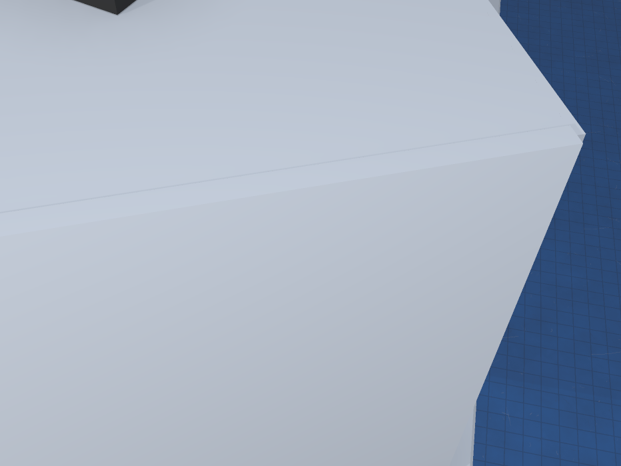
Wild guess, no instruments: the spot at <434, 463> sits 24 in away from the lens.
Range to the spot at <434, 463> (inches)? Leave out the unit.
16.3
